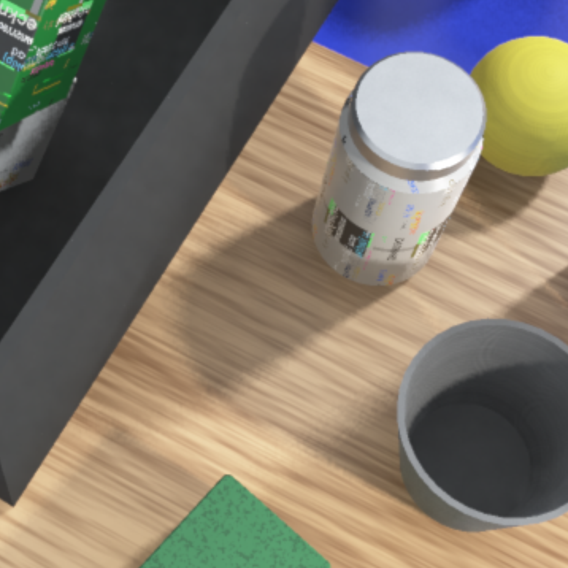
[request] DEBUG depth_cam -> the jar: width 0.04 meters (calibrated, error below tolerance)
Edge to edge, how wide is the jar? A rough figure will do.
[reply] 0.04 meters
